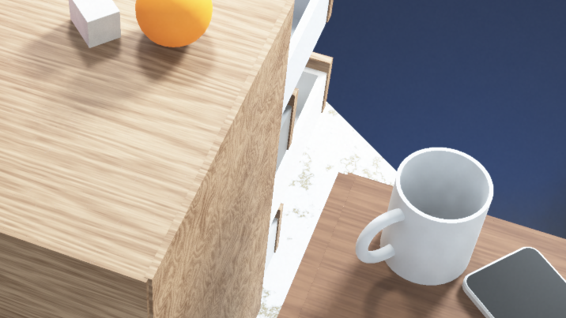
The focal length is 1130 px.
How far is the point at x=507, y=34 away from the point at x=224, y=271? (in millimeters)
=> 2079
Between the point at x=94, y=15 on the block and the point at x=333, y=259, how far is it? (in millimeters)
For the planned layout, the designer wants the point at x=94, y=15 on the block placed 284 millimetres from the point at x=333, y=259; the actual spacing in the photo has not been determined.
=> 278
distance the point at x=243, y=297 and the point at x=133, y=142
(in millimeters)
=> 379
